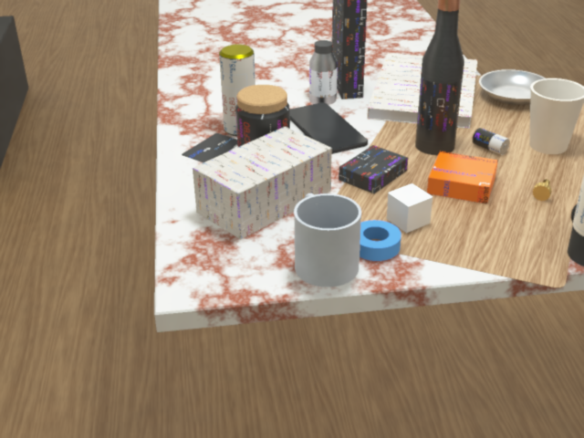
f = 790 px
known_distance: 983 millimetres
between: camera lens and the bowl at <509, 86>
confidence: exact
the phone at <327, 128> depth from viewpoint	888 millimetres
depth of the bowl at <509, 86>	983 millimetres
